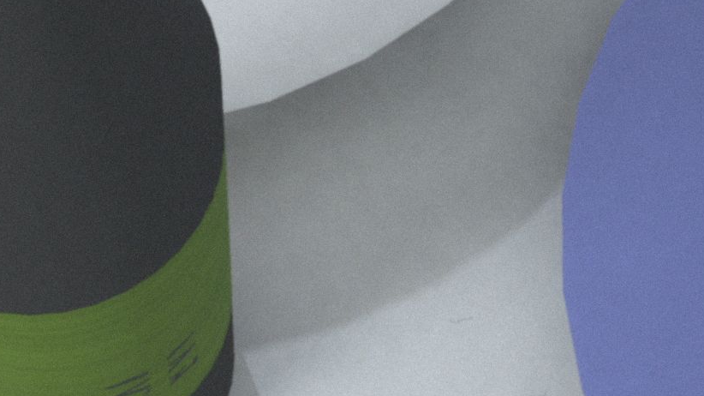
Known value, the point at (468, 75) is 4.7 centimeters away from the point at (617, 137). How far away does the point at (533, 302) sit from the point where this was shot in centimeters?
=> The depth is 54.7 cm.
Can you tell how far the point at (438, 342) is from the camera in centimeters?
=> It's 54.2 cm away.
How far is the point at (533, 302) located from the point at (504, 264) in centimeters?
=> It comes to 1.2 cm.
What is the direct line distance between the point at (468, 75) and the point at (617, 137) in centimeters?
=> 4.7 cm
